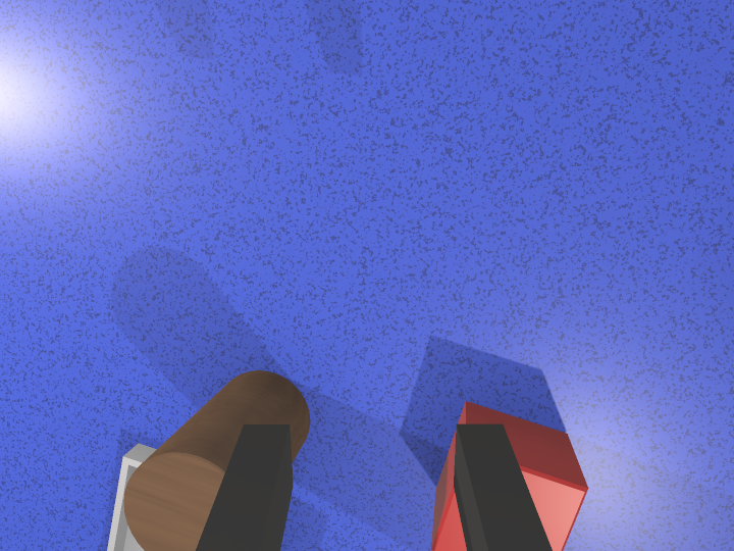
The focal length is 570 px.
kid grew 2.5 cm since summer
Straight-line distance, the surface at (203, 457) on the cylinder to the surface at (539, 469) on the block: 13.3 cm.
